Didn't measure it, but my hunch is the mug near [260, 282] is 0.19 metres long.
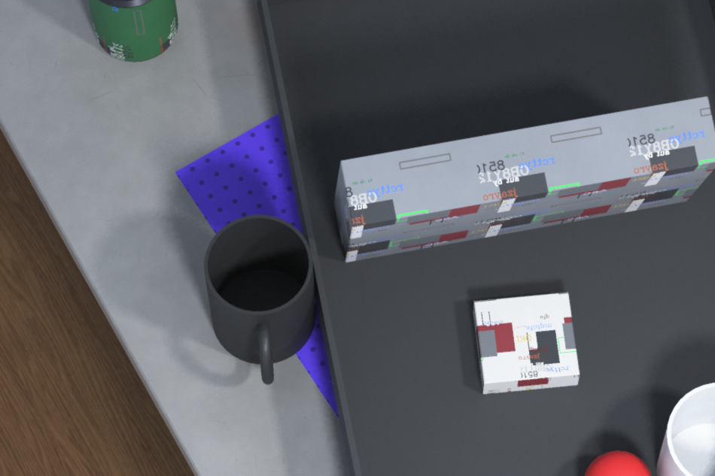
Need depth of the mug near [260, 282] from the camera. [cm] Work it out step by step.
True size: about 12.8 cm
Endpoints: (250, 216), (273, 363)
Apparent size = sqrt((273 - 250)^2 + (363 - 216)^2) = 149 px
Focal length: about 2790 px
Distance from the camera = focal length * true size / apparent size = 2790 * 12.8 / 149 = 239.7 cm
